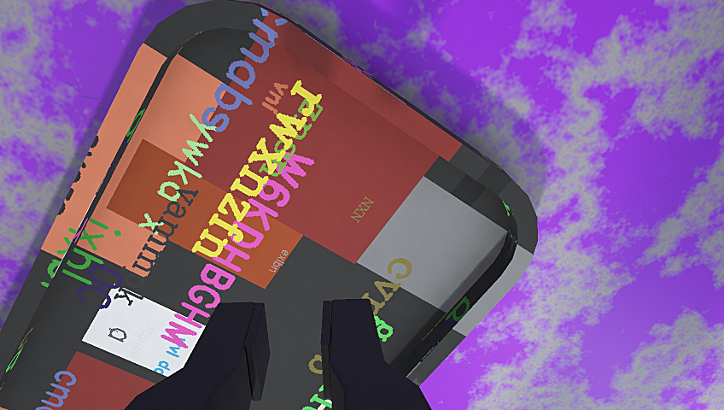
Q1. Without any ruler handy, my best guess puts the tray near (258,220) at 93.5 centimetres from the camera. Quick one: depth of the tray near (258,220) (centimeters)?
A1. 16.6

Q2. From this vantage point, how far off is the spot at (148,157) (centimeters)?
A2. 15.4

